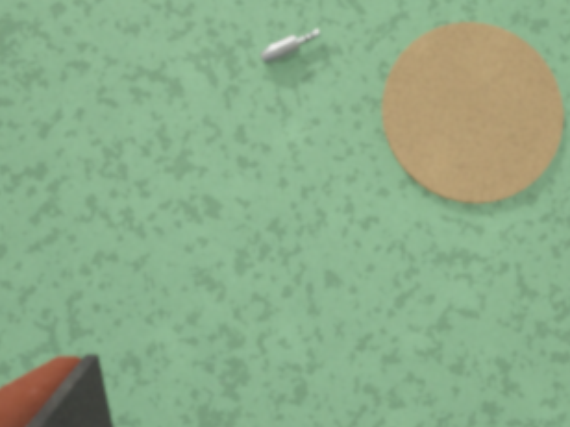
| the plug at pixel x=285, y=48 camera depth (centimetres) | 38 |
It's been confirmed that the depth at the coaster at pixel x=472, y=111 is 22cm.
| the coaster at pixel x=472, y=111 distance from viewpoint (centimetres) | 22 |
